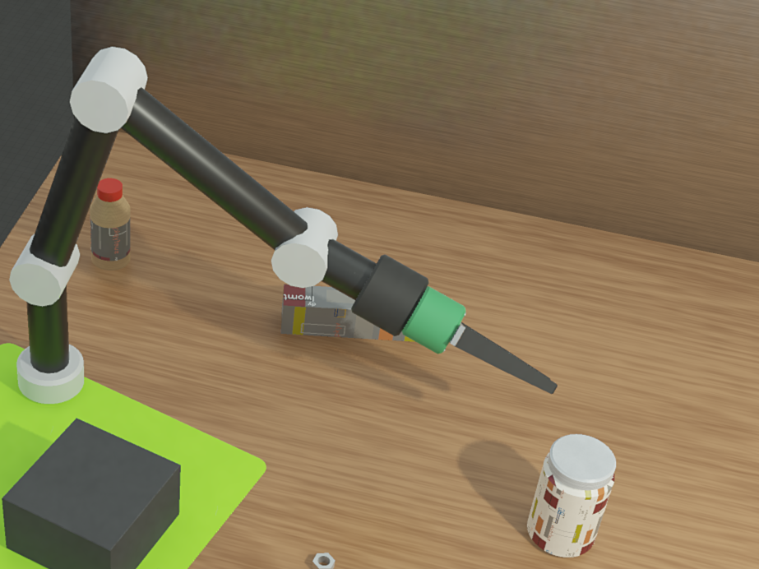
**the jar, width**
Measured across, the jar comes to 0.2 feet.

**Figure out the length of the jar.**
The longest visible dimension of the jar is 0.4 feet.

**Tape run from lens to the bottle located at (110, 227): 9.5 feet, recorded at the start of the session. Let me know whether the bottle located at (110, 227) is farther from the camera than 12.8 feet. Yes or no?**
no

